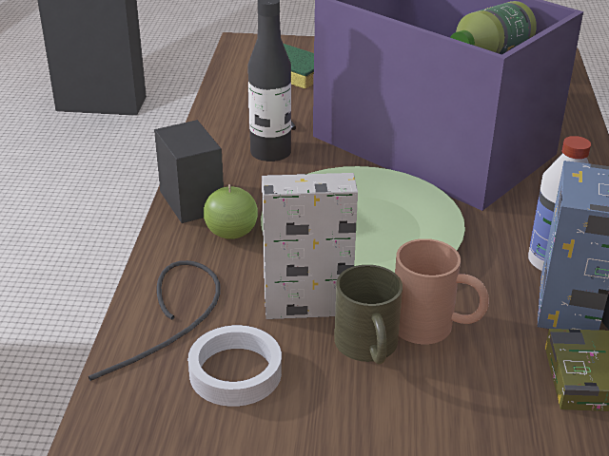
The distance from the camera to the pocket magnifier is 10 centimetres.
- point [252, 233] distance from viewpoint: 119 centimetres
